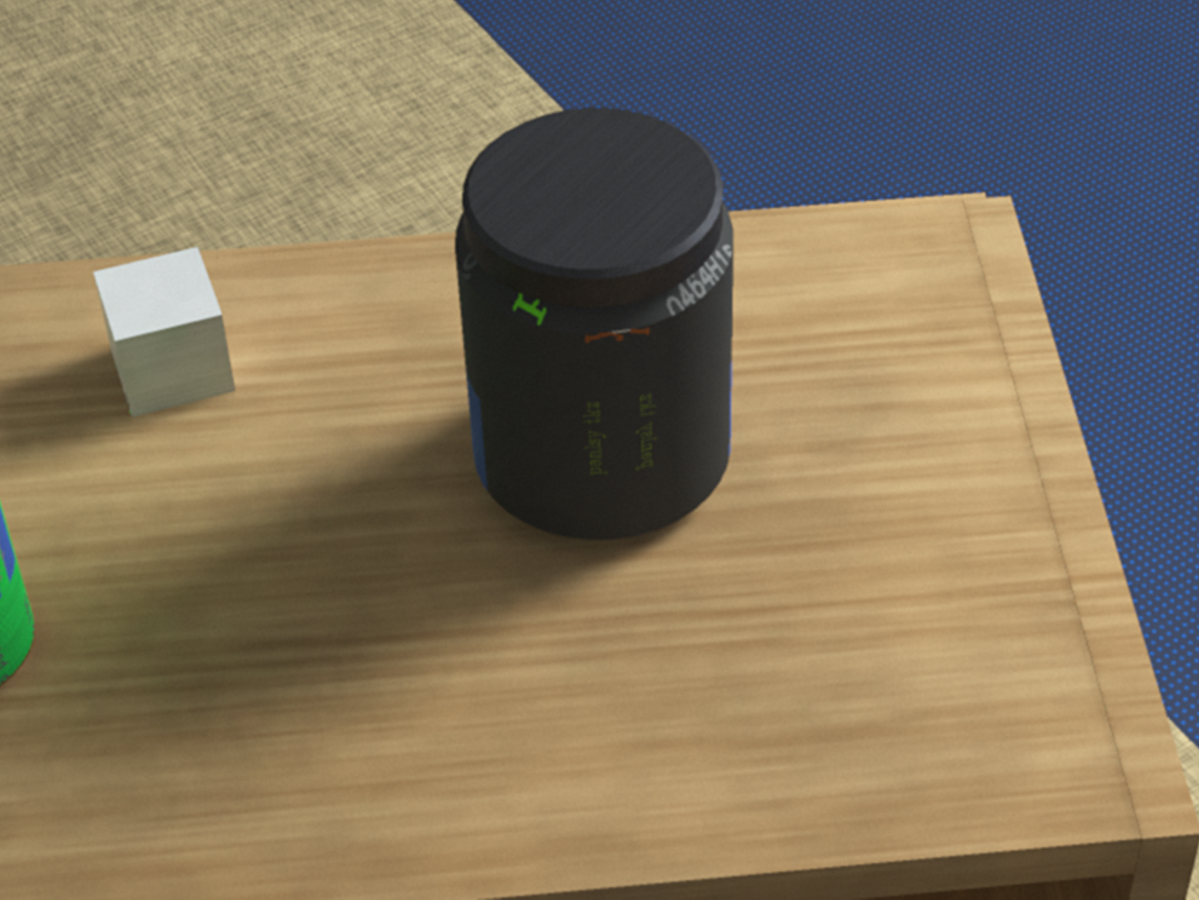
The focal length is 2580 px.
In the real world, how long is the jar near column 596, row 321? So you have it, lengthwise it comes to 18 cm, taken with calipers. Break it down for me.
Actual span ≈ 18.0 cm (your figure)
No estimate is needed, so the answer is 18.0 cm.
